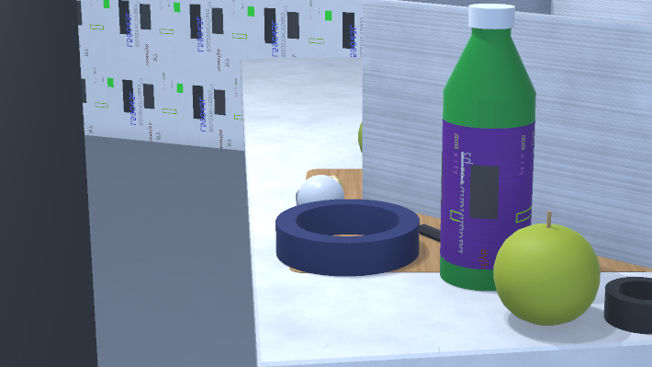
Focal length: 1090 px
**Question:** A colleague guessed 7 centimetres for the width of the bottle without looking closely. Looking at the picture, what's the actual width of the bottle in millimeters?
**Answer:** 60 millimeters

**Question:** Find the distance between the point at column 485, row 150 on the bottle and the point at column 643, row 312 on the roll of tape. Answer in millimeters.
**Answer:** 140 millimeters

